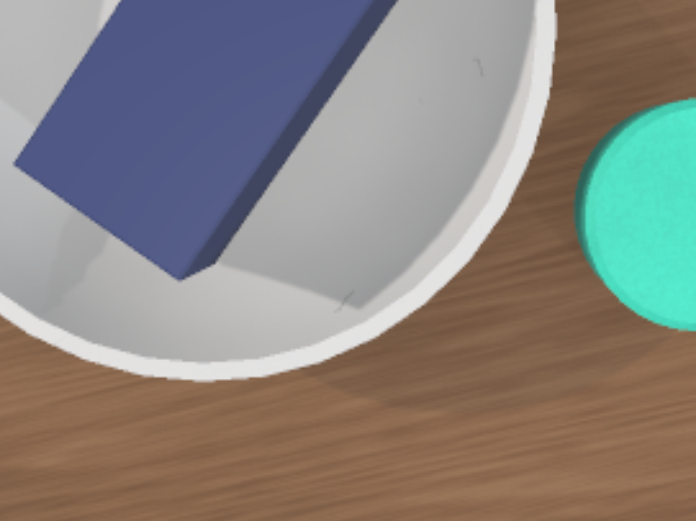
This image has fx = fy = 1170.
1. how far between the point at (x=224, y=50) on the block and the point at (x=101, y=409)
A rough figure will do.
8 centimetres
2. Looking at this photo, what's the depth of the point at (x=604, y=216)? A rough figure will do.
18 centimetres
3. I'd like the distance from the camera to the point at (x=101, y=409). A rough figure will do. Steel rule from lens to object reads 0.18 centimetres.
0.18 centimetres can't be right. It looks like about 22 centimetres.
